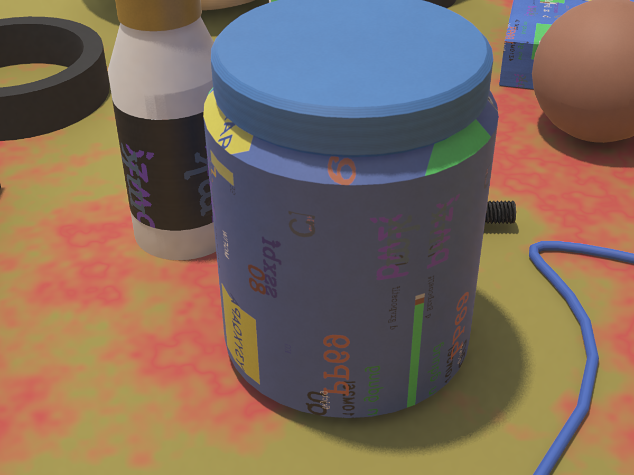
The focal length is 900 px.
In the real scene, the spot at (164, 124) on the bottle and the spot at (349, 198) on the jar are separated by 114 mm, point to point.
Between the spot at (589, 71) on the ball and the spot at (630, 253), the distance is 87 mm.
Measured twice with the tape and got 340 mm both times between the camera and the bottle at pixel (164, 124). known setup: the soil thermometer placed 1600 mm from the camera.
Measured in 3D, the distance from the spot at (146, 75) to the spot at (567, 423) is 194 mm.
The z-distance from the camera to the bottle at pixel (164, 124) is 340 mm.
